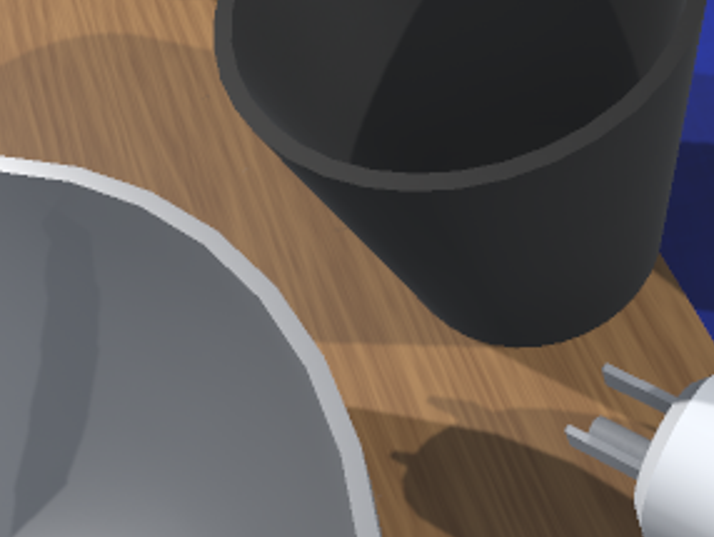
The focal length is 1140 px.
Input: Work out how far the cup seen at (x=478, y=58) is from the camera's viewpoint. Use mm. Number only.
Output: 236
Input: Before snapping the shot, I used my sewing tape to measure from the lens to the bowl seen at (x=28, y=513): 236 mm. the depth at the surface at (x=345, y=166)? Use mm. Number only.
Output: 165
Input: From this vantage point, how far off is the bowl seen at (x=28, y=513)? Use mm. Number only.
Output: 236
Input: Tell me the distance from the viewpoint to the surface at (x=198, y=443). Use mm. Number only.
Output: 218
